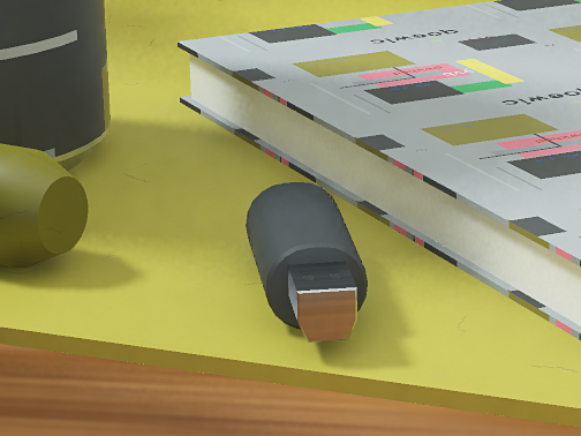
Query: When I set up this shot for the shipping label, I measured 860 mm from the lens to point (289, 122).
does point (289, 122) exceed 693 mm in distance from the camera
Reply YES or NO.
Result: YES
